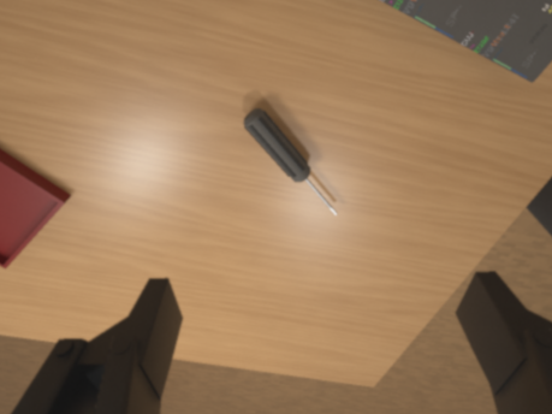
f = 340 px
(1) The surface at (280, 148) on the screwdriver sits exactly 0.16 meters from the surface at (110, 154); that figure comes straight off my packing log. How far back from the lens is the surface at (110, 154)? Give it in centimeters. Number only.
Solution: 31.4
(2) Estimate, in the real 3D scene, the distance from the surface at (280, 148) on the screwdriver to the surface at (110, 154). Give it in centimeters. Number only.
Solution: 16
